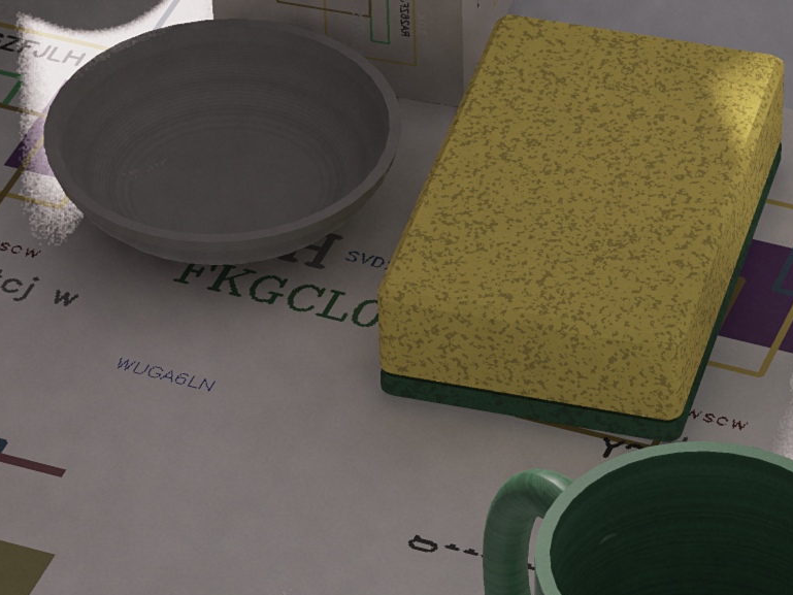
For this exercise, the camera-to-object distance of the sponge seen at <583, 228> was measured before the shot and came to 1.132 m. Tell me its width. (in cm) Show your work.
Distance from the camera ≈ 113.2 cm (given)
Endpoints: (418, 197), (747, 253)
Span in the image = sqrt((747 - 418)^2 + (253 - 197)^2) = 334 px
Focal length ≈ 5020 px
Physical span = distance from the camera * span in the image / focal length = 113.2 * 334 / 5020 = 7.5 cm
